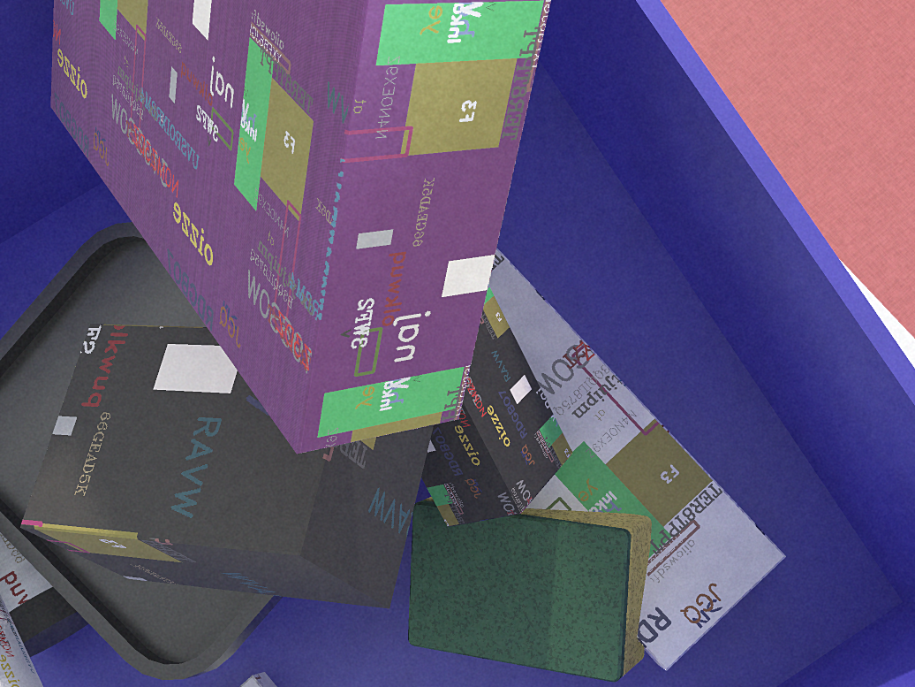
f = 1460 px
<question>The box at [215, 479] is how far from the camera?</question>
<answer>about 51.2 centimetres</answer>
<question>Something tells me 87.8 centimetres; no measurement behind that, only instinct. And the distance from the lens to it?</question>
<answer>about 51.2 centimetres</answer>
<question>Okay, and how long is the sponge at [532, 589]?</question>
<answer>about 10.3 centimetres</answer>
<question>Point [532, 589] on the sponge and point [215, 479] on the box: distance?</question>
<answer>about 16.4 centimetres</answer>
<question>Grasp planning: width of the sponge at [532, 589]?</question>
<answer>about 6.8 centimetres</answer>
